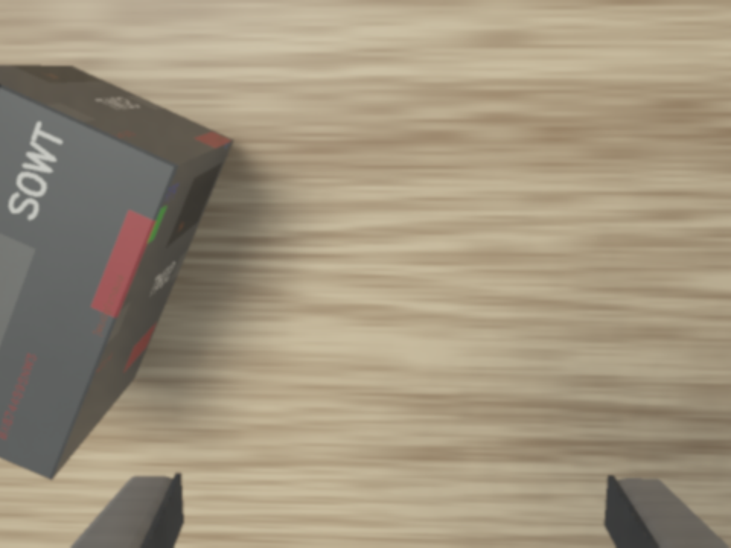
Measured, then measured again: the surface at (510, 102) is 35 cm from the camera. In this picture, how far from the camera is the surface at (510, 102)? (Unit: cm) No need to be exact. 35 cm.
